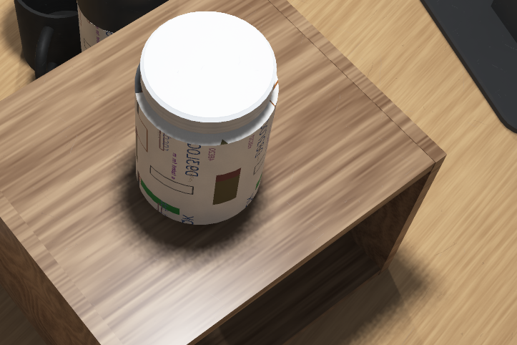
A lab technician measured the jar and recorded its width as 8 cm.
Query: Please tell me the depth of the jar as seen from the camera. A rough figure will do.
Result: approx. 54 cm
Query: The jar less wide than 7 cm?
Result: no
